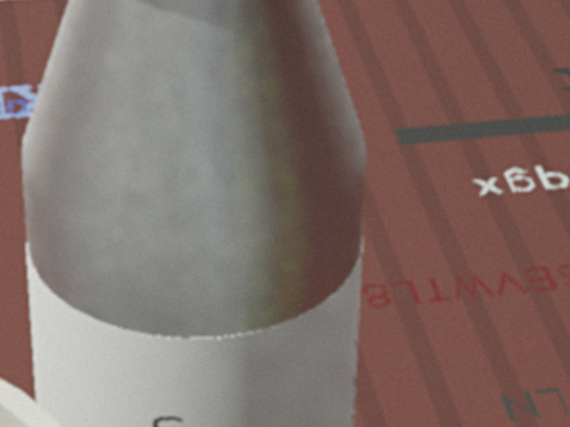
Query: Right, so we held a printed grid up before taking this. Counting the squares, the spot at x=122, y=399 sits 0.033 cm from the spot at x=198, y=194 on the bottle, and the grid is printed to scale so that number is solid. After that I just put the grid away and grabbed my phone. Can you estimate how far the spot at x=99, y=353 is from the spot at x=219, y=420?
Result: About 0.018 m
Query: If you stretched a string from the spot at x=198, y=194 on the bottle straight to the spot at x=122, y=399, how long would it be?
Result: I think there's been a mix-up: it looks like 0.033 m, not 0.033 cm.
